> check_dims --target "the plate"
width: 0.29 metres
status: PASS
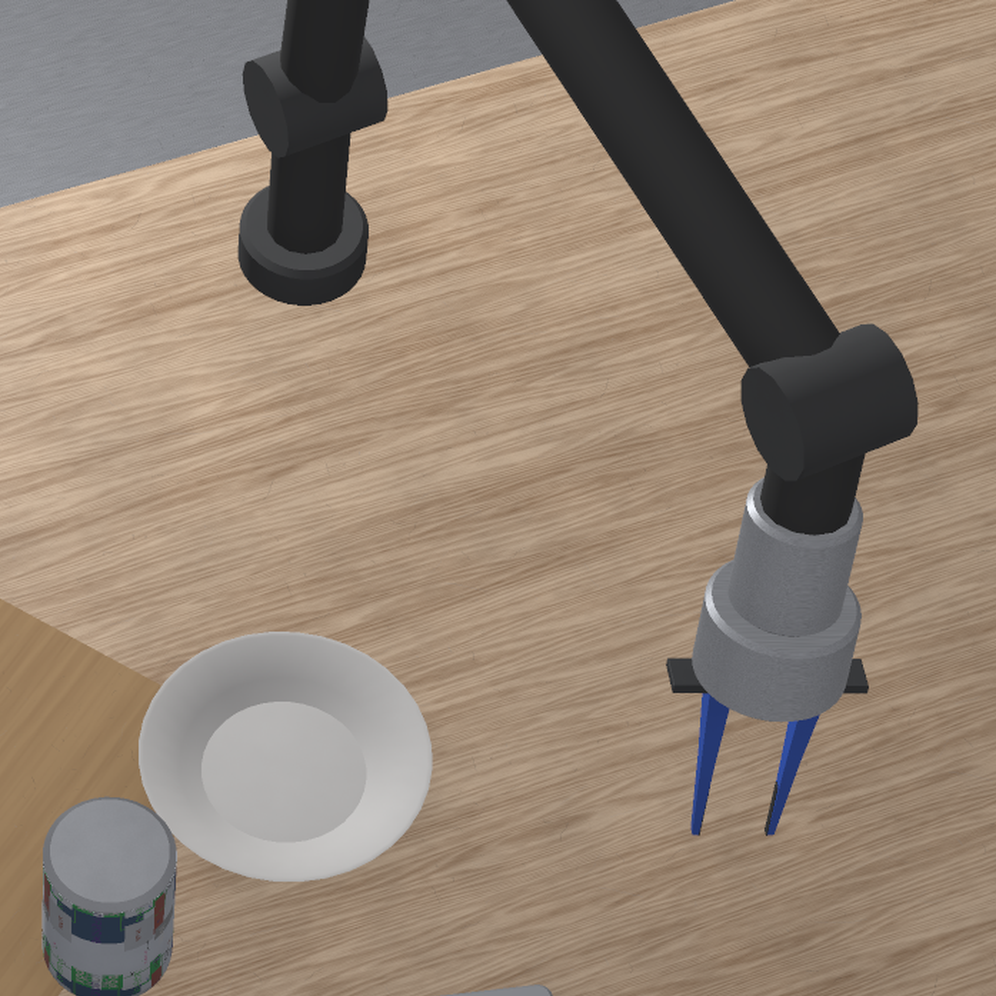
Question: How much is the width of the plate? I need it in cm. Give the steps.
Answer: Actual size = 29.0 cm (your figure)
Answer: 29.0 cm
